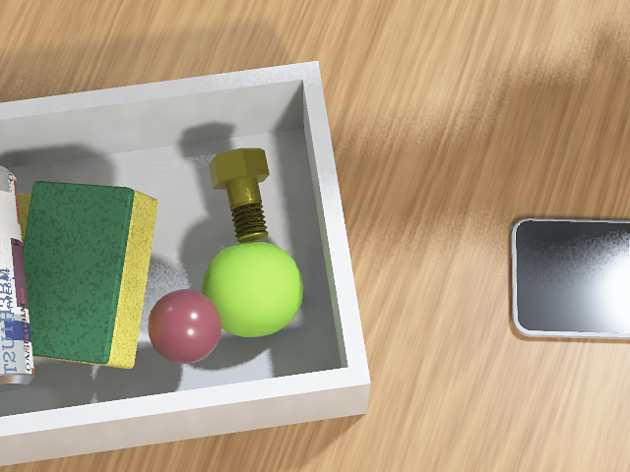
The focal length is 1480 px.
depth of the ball about 32.8 inches
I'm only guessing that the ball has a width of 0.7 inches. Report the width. about 1.6 inches
